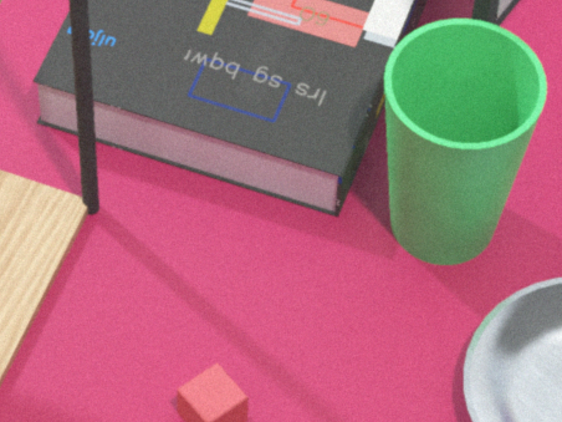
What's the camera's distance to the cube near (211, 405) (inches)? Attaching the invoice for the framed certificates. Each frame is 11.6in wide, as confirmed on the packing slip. 41.2in from the camera.
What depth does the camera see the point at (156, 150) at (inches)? It's about 44.9in away.
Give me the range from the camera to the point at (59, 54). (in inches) The point at (59, 54) sits about 44.7in away.
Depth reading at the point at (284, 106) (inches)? The camera is 44.2in from the point at (284, 106).
